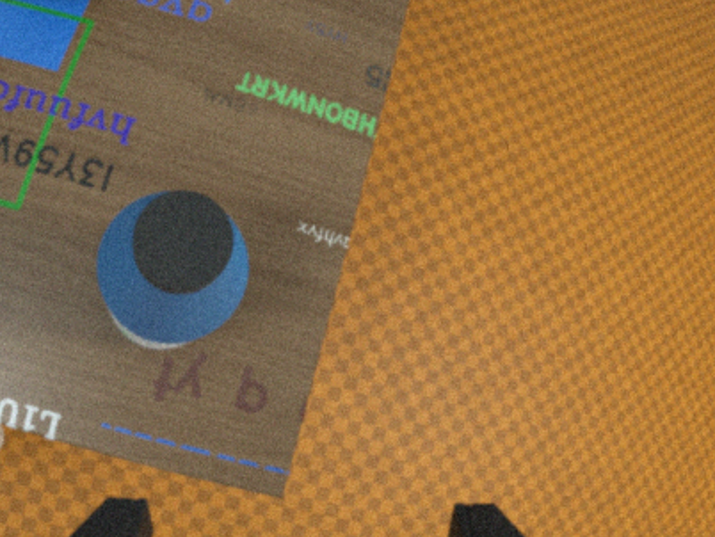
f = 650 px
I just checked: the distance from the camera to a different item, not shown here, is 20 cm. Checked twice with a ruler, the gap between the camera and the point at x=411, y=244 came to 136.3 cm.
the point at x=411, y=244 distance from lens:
136.3 cm.
